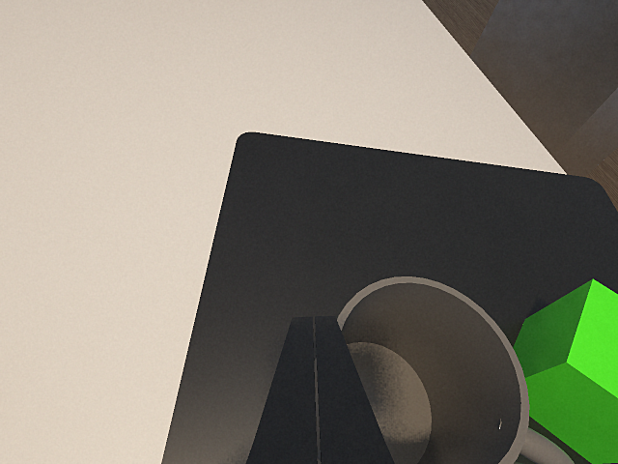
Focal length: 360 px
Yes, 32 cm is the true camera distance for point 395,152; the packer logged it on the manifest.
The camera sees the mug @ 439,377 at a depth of 18.4 cm.
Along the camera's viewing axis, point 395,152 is 32 cm out.
